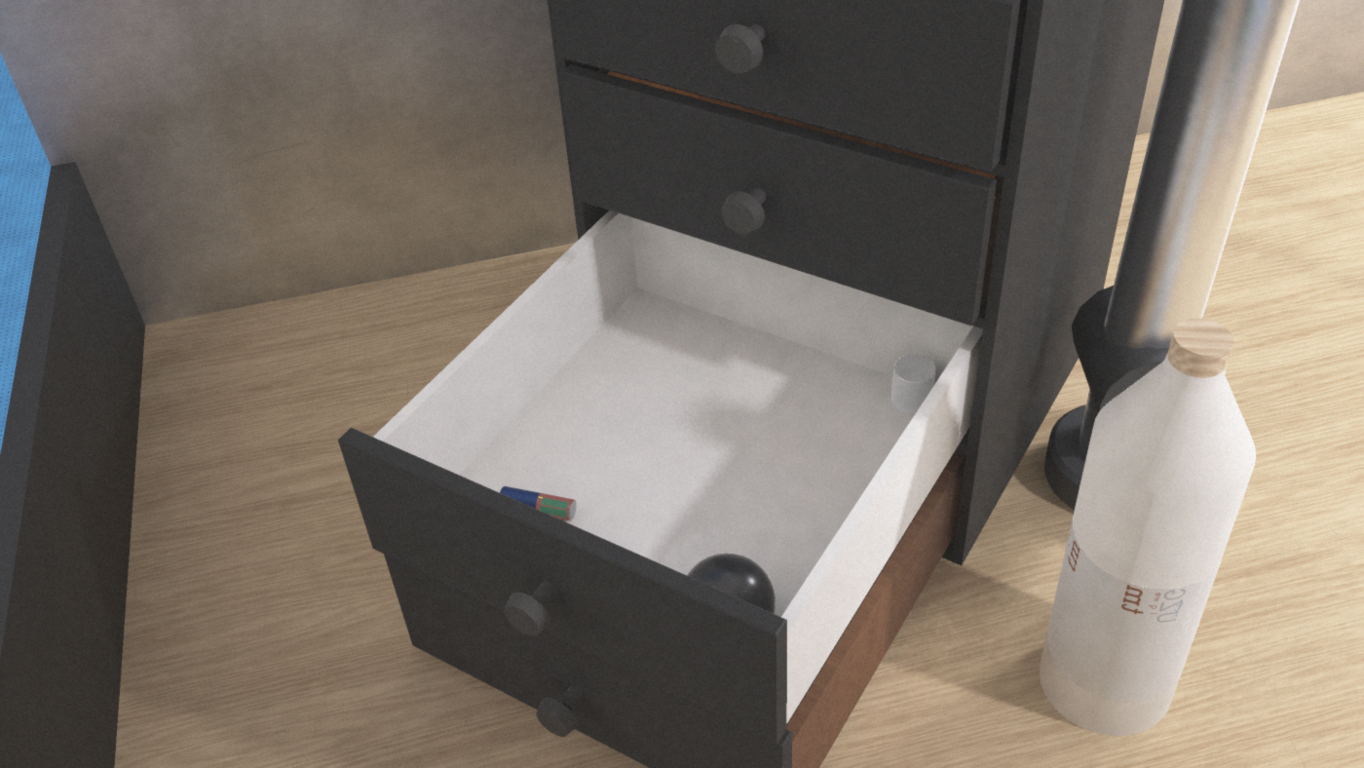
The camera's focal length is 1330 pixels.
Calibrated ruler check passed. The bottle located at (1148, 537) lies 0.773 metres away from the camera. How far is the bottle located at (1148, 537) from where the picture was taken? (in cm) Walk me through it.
Depth = 77.3 cm (from the question)
No estimate is needed, so the answer is 77.3 cm.
